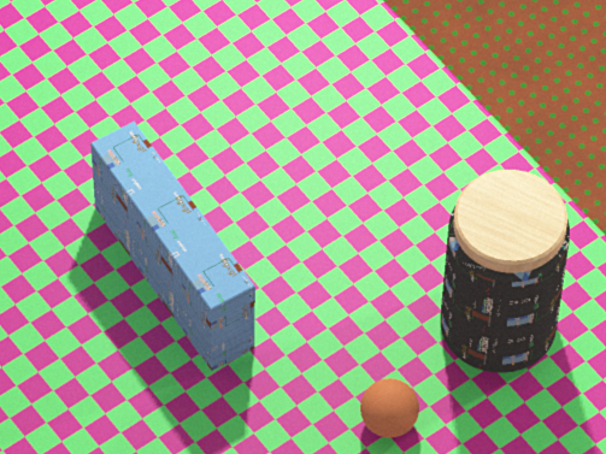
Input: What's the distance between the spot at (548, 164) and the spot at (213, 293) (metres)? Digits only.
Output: 1.06
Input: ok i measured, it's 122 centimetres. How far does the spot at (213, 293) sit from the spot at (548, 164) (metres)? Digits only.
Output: 1.22
